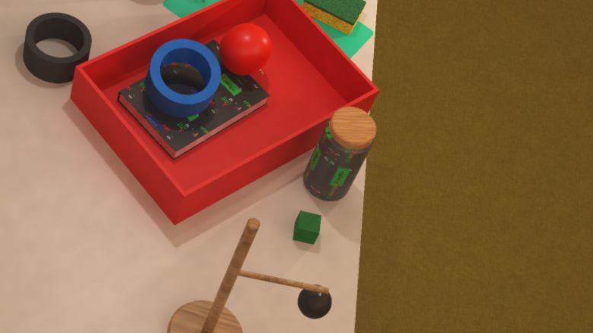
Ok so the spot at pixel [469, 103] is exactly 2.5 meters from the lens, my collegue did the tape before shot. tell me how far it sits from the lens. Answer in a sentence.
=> The depth of the spot at pixel [469, 103] is 2.5 meters.
